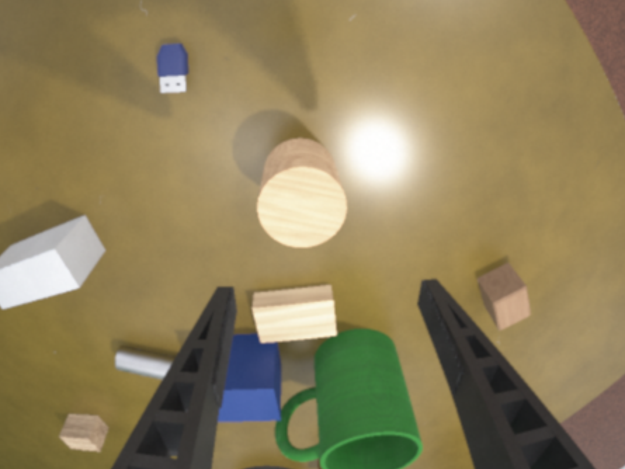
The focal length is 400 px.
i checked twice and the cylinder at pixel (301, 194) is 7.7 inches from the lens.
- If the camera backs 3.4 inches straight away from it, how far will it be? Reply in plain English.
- It works out to 11.1 inches.
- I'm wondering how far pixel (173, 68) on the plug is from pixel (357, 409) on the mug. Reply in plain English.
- 9.4 inches
